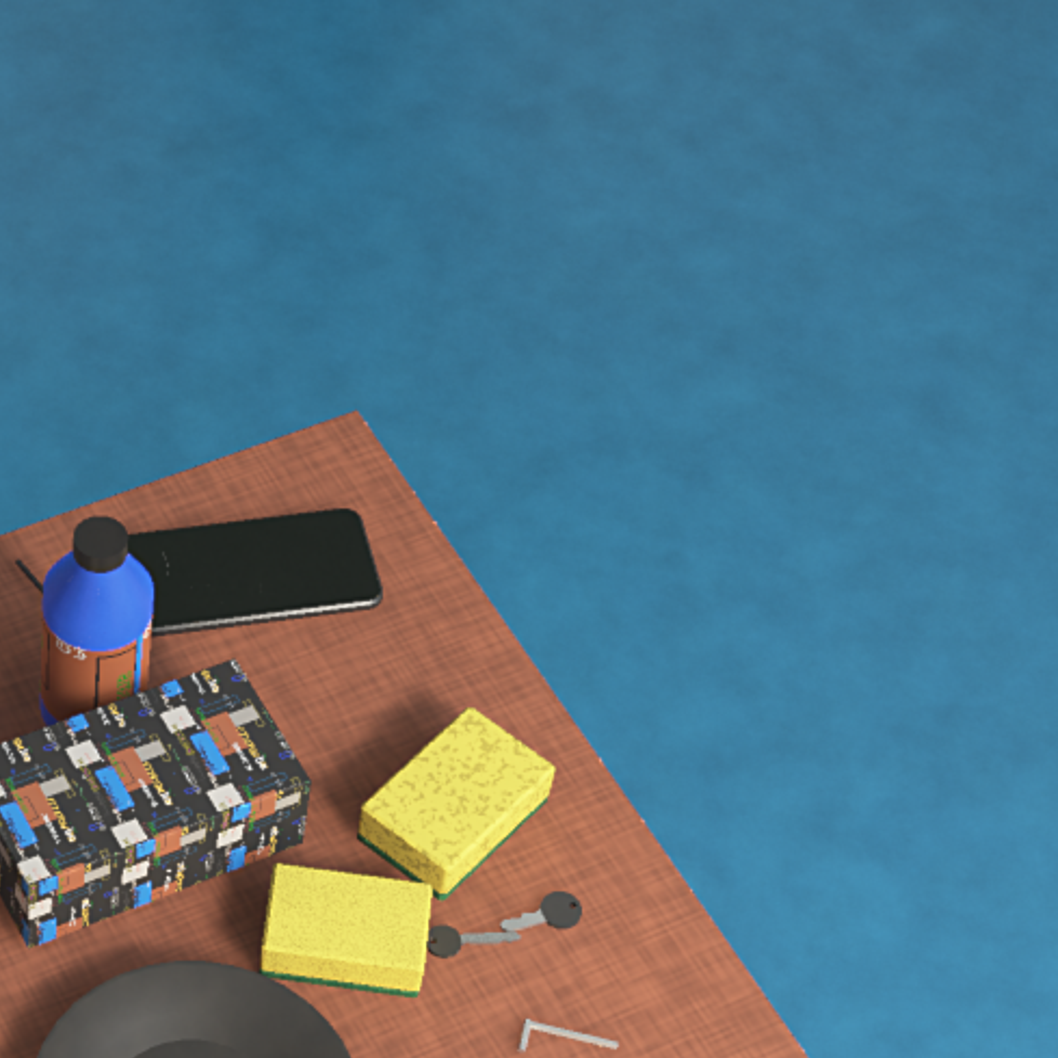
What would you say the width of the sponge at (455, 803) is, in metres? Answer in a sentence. The width across the sponge at (455, 803) works out to 0.07 meters.
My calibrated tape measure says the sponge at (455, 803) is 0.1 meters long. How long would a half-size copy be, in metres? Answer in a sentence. That comes to 0.05 meters.
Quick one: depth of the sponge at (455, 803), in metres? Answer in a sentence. The distance between the lens and the sponge at (455, 803) is 1.77 meters.
